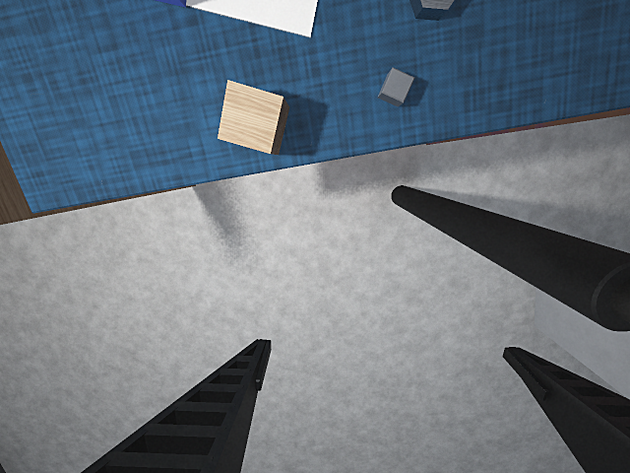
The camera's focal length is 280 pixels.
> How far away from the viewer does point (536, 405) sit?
About 151 cm.
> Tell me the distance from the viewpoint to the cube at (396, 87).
About 26 cm.
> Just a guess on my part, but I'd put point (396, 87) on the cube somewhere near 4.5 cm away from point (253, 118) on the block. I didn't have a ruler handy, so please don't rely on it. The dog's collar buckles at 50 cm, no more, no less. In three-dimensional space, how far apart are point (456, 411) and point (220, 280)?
About 146.6 cm.
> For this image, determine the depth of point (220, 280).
About 135.9 cm.
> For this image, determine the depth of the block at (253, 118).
About 24.6 cm.
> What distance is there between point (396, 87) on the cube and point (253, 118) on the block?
About 13.6 cm.
